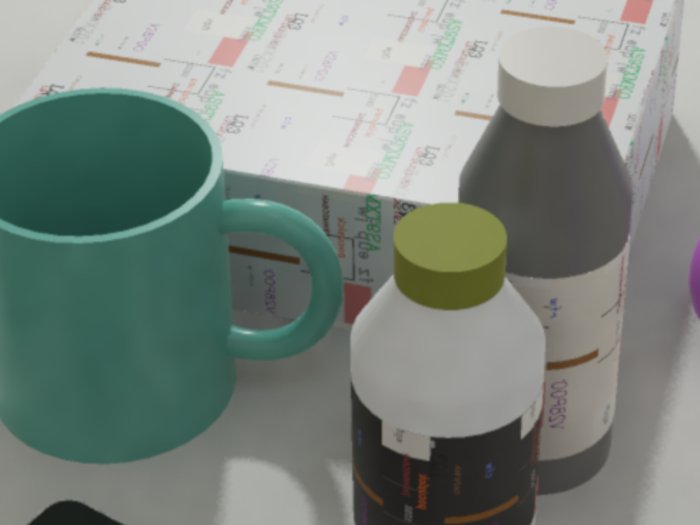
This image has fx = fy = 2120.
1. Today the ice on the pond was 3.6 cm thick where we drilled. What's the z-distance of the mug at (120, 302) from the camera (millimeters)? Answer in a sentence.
The mug at (120, 302) sits about 624 millimetres away.
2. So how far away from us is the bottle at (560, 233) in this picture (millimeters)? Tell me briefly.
586 millimetres, roughly.
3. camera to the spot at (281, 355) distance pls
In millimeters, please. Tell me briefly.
Roughly 669 millimetres.
